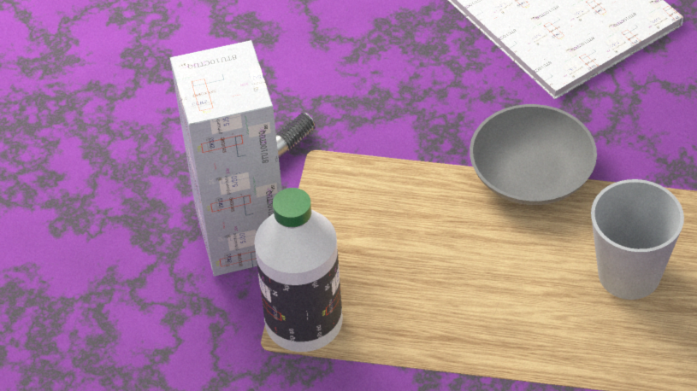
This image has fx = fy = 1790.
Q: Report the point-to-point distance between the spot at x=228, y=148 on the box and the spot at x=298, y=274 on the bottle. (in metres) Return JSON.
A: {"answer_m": 0.12}
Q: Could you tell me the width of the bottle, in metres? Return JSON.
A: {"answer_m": 0.06}
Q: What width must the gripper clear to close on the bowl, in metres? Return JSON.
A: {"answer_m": 0.11}
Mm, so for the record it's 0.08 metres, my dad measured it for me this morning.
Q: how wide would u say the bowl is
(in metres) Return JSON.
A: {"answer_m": 0.08}
